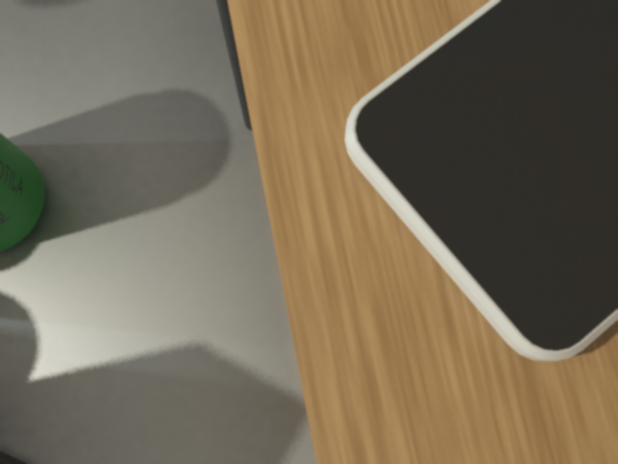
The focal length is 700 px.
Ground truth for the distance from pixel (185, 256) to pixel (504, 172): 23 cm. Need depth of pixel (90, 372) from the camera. about 32 cm
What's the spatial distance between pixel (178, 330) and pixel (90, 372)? about 4 cm
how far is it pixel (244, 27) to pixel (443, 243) about 6 cm
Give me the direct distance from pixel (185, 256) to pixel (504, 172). 23 cm
